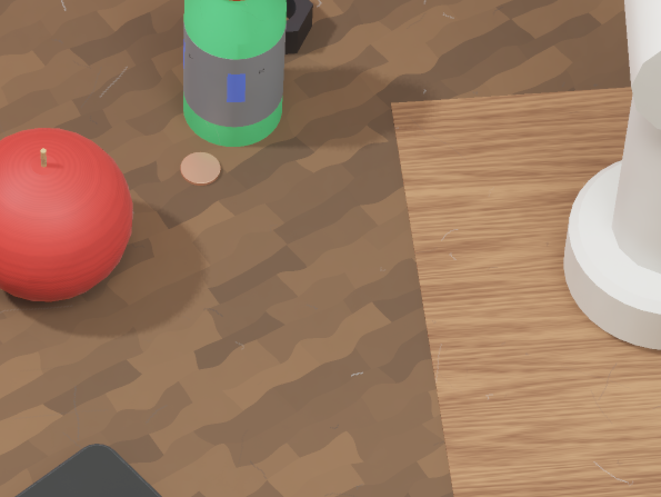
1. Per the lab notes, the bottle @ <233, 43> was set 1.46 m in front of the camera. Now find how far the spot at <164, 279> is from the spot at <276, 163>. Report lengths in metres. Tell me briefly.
As the crow flies, the spot at <276, 163> to the spot at <164, 279> is 0.07 m.
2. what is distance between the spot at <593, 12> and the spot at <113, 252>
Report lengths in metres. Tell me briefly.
From the spot at <593, 12> to the spot at <113, 252> it is 0.25 m.
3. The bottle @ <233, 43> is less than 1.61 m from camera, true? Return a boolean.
true
